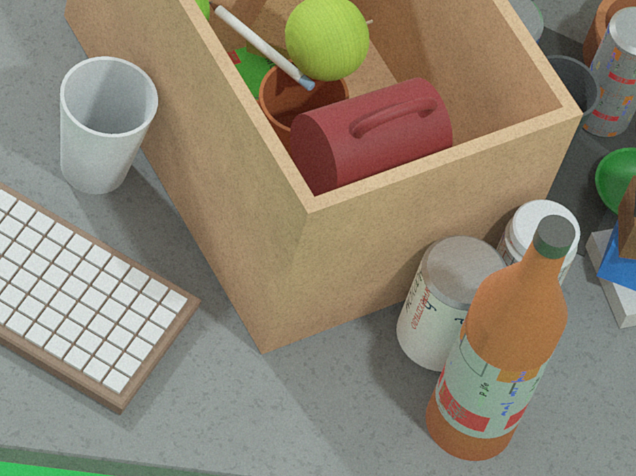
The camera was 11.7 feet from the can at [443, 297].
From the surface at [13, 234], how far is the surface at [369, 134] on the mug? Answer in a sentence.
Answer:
The straight-line distance between the surface at [369, 134] on the mug and the surface at [13, 234] is 1.5 feet.
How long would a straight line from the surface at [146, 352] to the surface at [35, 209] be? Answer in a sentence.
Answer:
Measured point to point, the surface at [146, 352] and the surface at [35, 209] are 0.8 feet apart.
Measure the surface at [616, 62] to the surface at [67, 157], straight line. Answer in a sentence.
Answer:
Between the surface at [616, 62] and the surface at [67, 157], the distance is 2.2 feet.
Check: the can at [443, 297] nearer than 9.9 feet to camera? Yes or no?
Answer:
No
